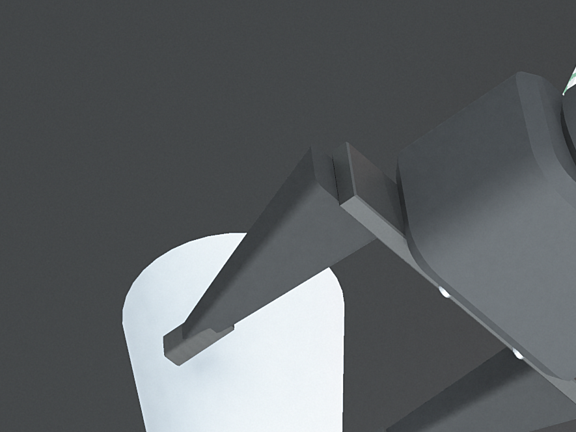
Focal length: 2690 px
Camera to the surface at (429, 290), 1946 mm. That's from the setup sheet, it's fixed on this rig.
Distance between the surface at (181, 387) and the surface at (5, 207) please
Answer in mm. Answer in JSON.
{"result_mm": 1248}
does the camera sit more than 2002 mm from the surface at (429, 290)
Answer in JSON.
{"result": false}
